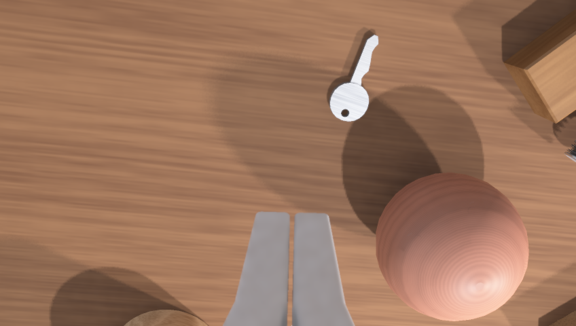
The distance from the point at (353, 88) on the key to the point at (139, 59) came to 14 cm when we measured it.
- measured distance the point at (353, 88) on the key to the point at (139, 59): 14 cm
